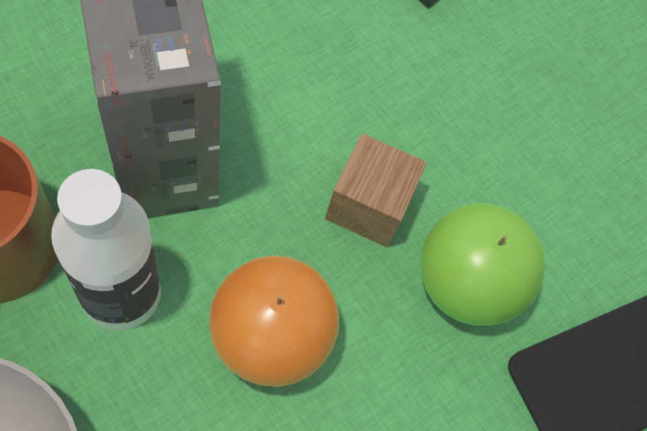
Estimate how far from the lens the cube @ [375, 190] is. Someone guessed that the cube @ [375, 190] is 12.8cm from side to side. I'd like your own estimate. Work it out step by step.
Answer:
Real size ≈ 4.7 cm
Endpoints: (341, 175), (408, 205)
Apparent size = √((408 − 341)² + (205 − 175)²) = 73 px
Focal length ≈ 820 px
Depth = focal length × real size ÷ apparent size = 820 × 4.7 ÷ 73 = 52.8 cm
